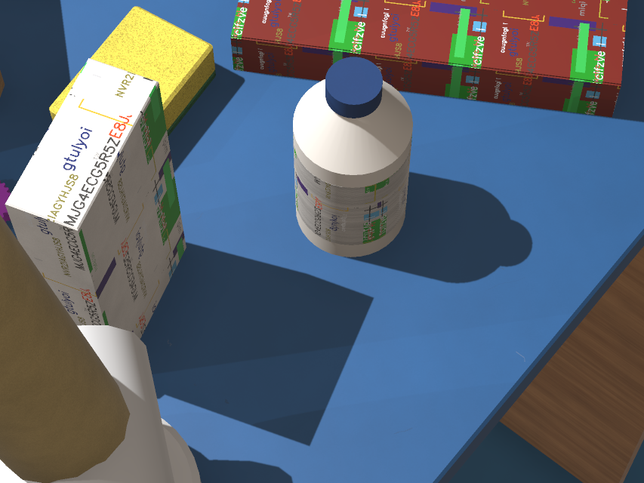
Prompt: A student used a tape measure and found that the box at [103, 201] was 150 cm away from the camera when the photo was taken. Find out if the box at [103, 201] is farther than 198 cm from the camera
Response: no

